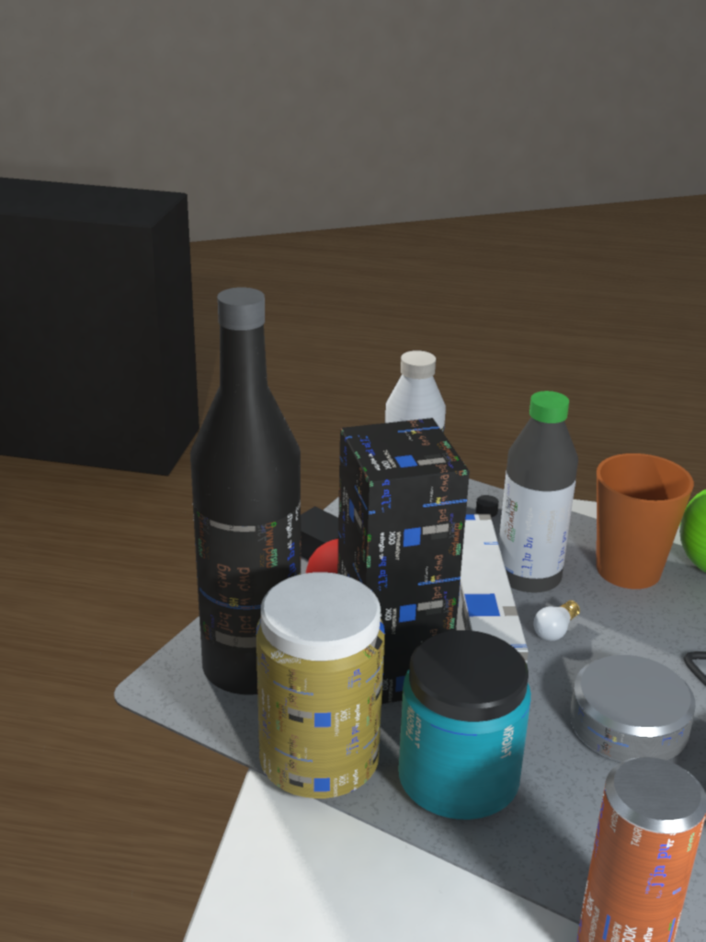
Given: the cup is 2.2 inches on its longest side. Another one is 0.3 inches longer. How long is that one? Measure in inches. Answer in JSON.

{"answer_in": 2.5}

